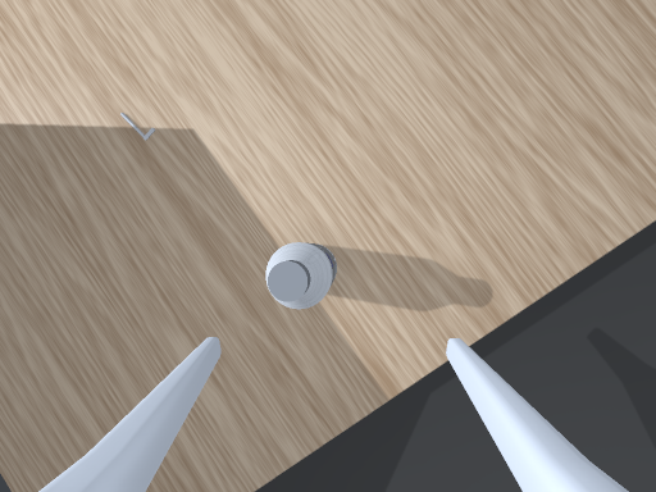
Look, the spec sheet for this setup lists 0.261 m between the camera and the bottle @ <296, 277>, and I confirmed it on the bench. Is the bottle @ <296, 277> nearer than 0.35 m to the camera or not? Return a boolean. true
